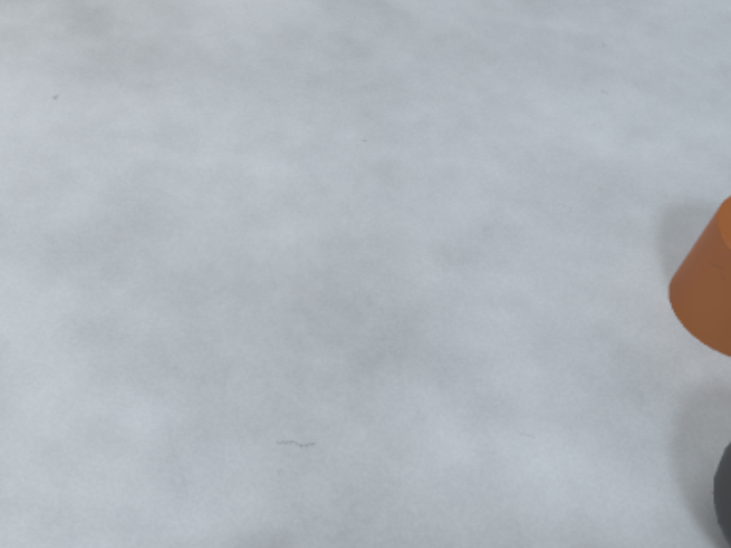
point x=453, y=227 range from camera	26 centimetres
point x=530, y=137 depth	30 centimetres
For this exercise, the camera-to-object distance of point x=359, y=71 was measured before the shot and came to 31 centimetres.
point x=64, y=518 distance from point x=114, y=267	7 centimetres
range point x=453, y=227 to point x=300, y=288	6 centimetres
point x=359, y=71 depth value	31 centimetres
